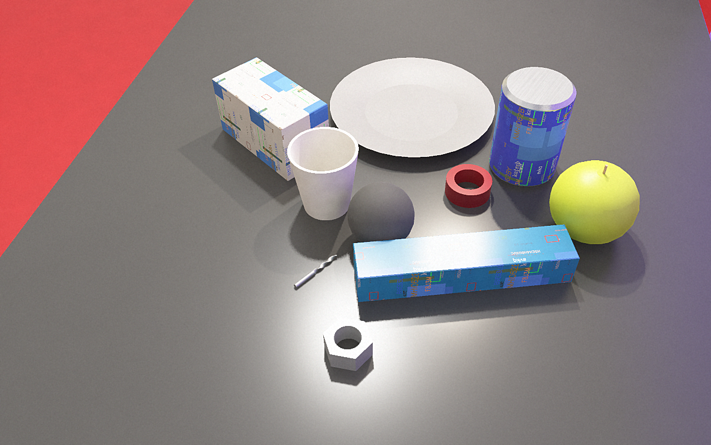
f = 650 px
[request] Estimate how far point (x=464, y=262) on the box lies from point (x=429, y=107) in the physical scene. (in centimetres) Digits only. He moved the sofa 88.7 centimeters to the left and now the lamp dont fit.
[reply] 28
